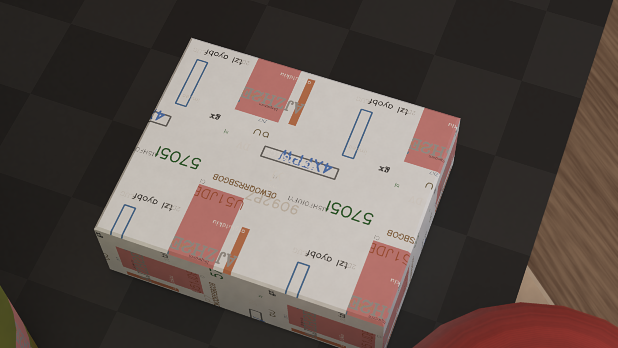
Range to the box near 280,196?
337mm
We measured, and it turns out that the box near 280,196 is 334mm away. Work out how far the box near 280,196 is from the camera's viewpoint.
334mm
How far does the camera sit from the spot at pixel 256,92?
351mm
